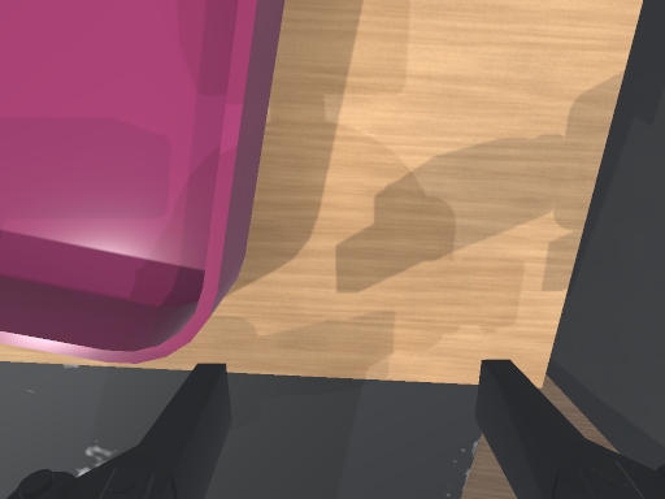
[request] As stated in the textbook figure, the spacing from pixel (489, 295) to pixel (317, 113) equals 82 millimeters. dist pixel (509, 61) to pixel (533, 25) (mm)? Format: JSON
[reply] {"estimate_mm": 10}
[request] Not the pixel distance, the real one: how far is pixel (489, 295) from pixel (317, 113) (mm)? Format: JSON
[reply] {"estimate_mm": 82}
